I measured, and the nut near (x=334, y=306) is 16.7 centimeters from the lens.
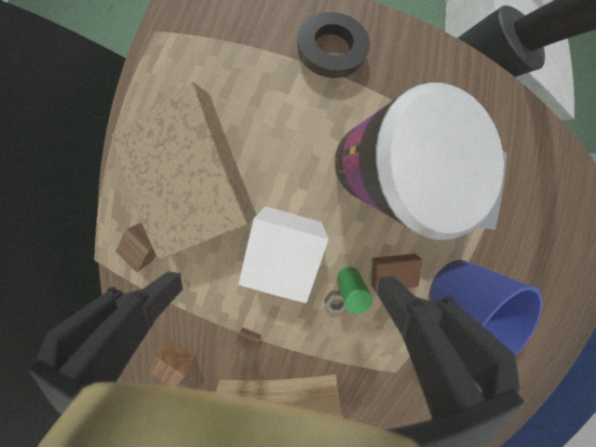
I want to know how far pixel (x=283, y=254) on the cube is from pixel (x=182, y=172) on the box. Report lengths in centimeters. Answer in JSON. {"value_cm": 6.9}
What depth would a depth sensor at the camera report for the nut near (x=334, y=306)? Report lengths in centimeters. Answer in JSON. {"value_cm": 16.7}
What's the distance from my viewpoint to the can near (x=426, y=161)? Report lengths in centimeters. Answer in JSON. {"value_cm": 6}
